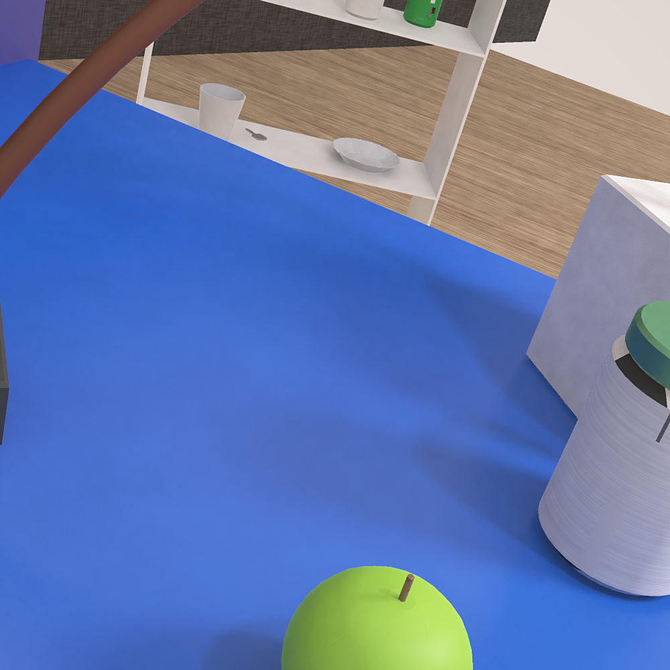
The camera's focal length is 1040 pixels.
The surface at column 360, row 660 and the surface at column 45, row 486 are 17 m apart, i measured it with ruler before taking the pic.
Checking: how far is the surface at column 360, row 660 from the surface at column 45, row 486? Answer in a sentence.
That 17 m doesn't fit this picture. I'd estimate 17 cm.
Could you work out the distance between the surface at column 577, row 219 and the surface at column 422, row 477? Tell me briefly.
Roughly 277.7 cm.
